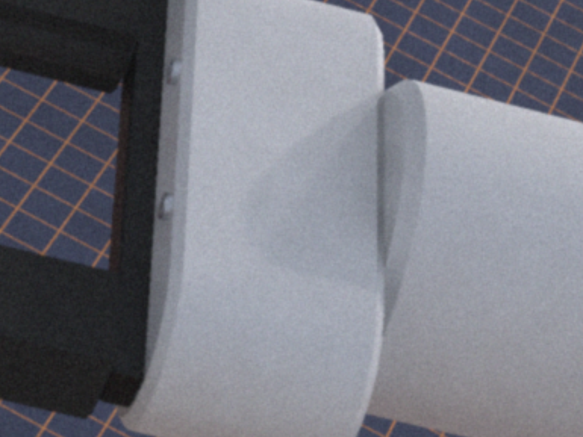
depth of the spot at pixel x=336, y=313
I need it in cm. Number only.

60.1

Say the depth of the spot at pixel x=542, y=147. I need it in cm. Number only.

62.8

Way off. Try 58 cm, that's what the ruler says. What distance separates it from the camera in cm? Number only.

58

